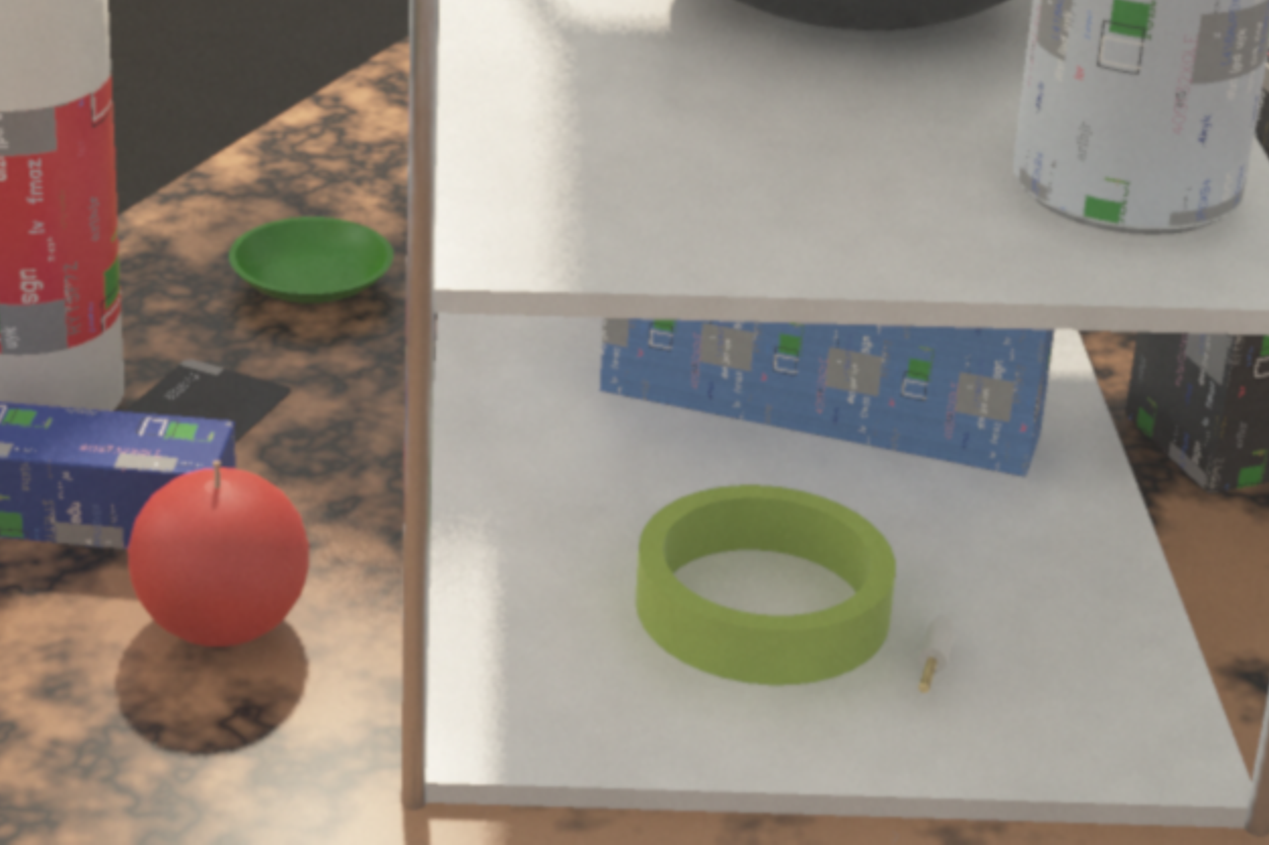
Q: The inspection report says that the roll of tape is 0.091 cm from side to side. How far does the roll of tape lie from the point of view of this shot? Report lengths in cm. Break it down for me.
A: 0.091 cm can't be right, so I'll go by the picture.
Actual size ~ 9.1 cm
Edges: (638, 573), (892, 596)
Size in pixels = sqrt((892 - 638)**2 + (596 - 573)**2) = 255 px
Focal length ~ 2670 px
Depth = focal length * actual size / size in pixels = 2670 * 9.1 / 255 = 95.3 cm
